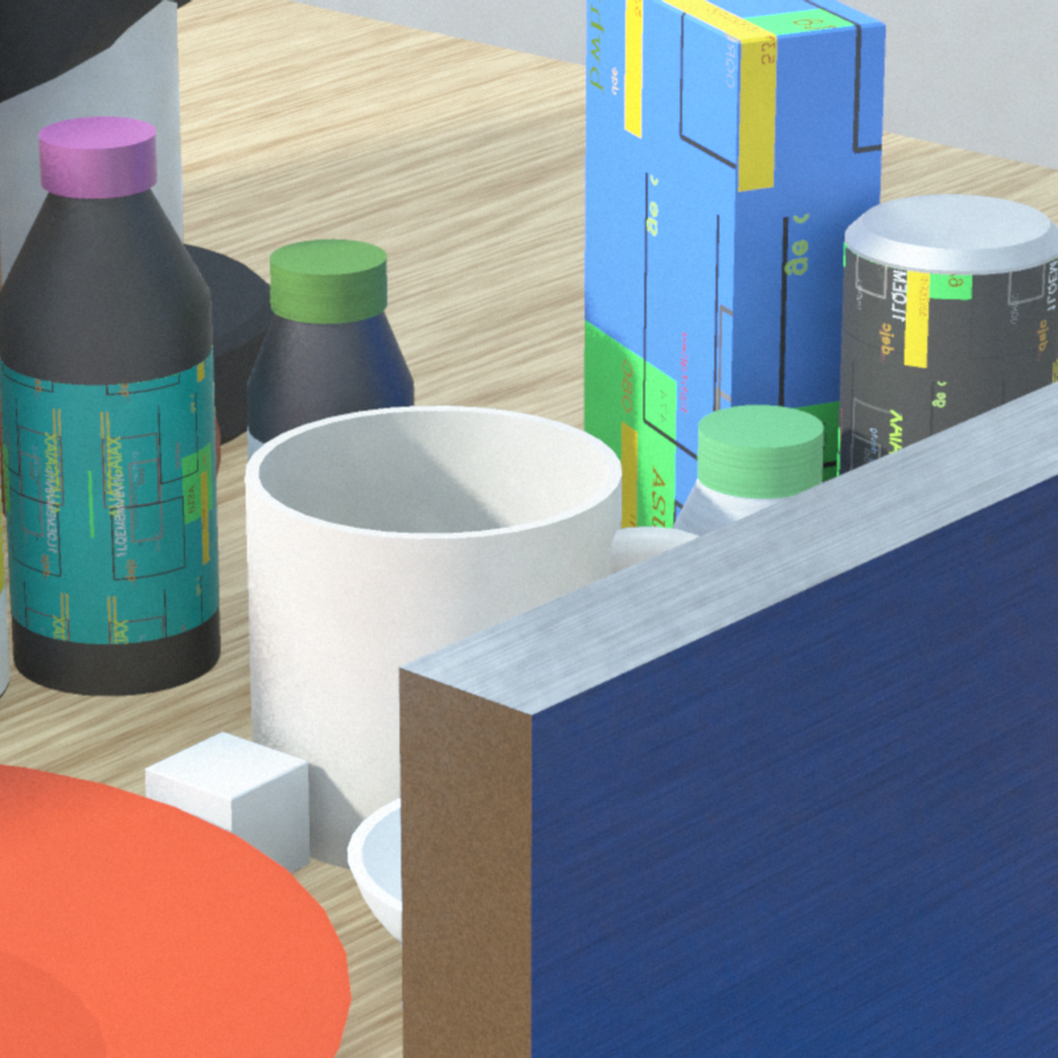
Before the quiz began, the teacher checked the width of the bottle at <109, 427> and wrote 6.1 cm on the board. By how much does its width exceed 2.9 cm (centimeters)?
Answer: 3.2
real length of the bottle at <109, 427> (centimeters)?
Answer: 16.8
